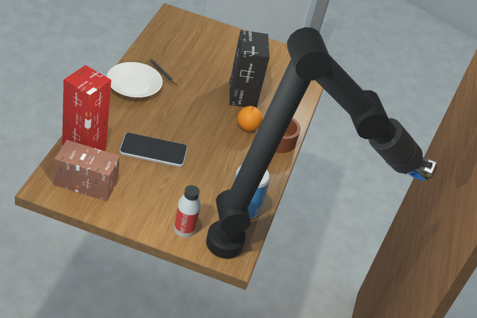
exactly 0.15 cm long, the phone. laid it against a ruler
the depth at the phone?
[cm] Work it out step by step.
0.15 cm can't be right, so I'll go by the picture.
True span ≈ 15.1 cm
Edge pixels: (121, 142), (185, 156)
Span in the image = sqrt((185 - 121)^2 + (156 - 142)^2) = 66 px
Focal length ≈ 750 px
Distance from the camera = focal length * true span / span in the image = 750 * 15.1 / 66 = 171.6 cm
